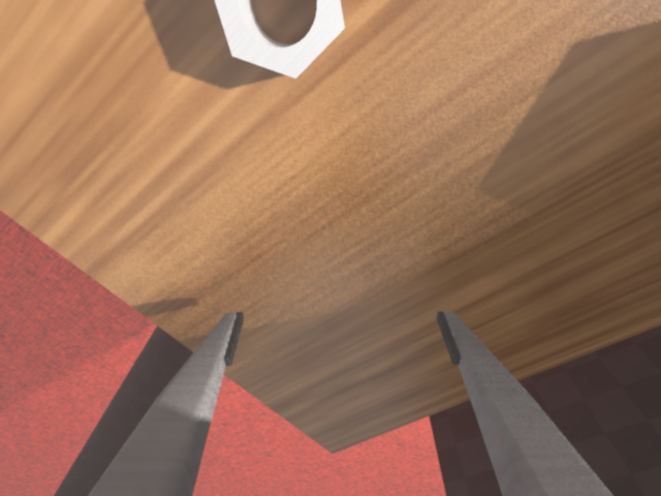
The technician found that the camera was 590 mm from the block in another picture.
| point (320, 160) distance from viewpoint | 135 mm |
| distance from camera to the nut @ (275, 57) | 102 mm |
